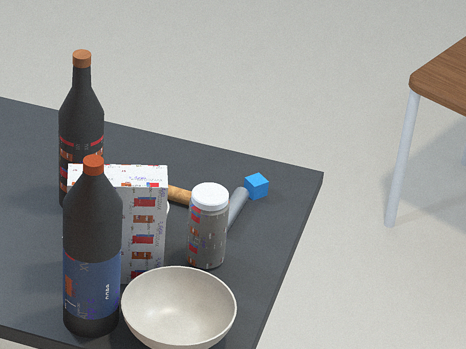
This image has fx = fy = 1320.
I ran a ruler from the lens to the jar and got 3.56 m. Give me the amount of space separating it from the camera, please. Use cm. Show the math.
Distance = 356.0 cm, as given
There's nothing to calculate: the depth is 356.0 cm.
